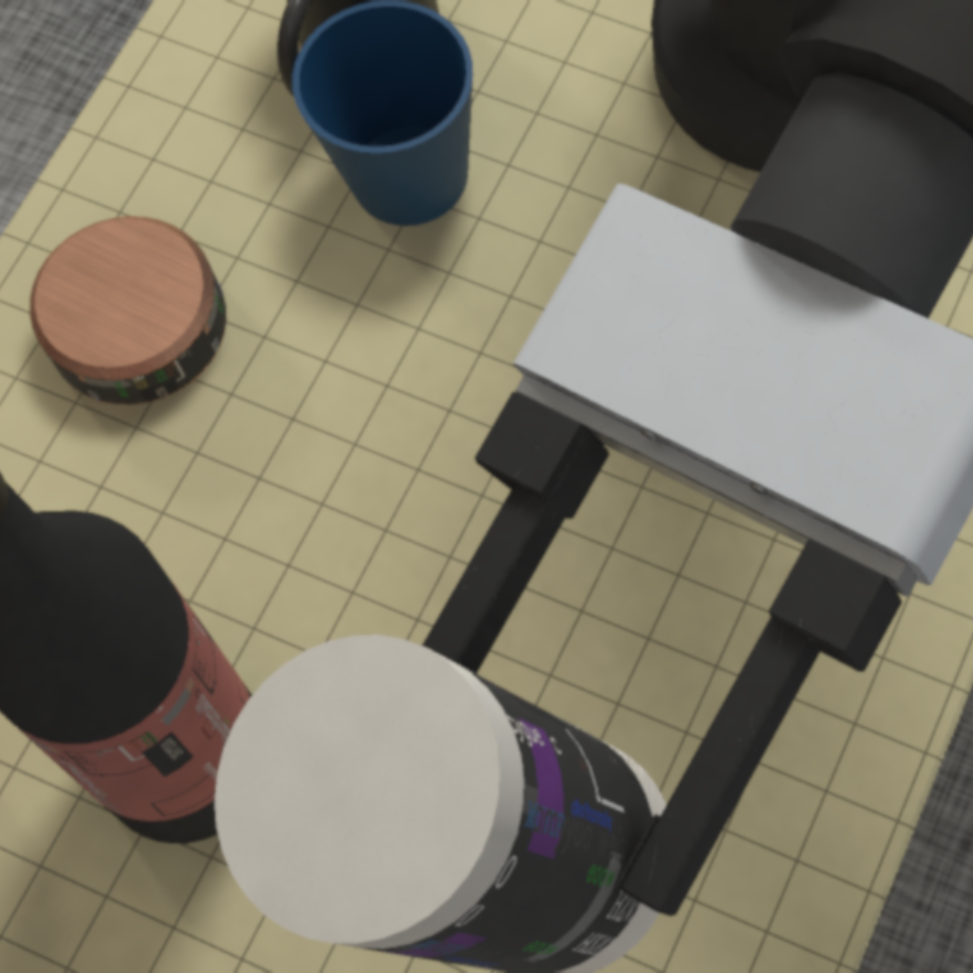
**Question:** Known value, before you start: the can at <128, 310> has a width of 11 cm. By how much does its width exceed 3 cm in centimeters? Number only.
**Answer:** 8

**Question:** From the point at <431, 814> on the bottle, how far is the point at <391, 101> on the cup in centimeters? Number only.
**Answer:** 82.4

